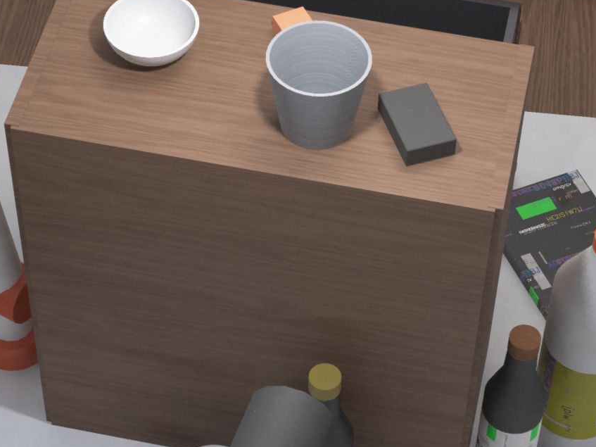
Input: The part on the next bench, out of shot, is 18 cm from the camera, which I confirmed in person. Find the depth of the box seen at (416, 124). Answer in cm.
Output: Roughly 167 cm.
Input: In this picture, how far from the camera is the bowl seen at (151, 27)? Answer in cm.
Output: Looks like 176 cm.
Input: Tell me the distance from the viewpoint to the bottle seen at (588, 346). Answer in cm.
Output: 186 cm.
